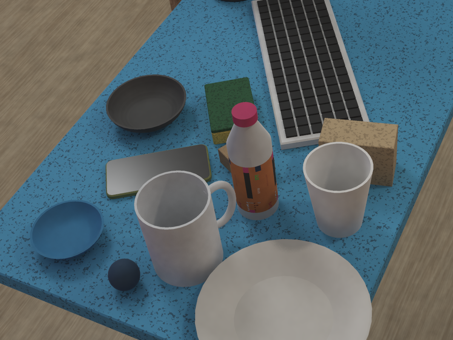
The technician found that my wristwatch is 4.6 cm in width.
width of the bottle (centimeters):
5
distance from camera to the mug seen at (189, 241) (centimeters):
88
